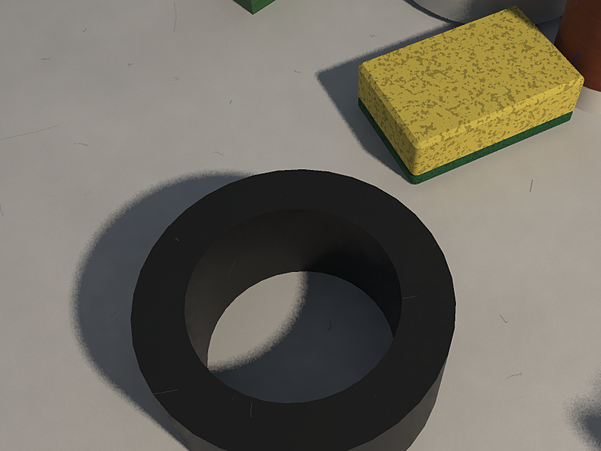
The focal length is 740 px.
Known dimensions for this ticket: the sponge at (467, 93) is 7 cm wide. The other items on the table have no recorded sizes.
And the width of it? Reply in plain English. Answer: Using the given value, 7 cm.
